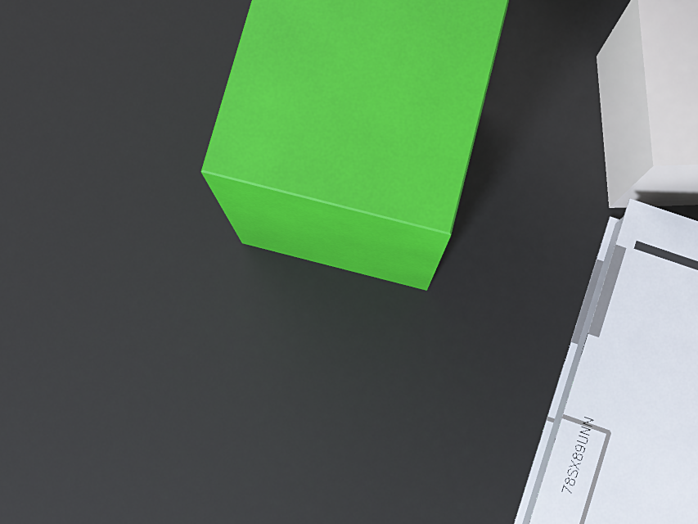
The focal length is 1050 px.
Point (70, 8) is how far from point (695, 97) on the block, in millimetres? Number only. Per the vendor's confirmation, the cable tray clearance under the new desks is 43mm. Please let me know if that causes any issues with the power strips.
184
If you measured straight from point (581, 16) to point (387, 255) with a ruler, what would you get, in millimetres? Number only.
108
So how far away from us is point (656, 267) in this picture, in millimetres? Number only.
278
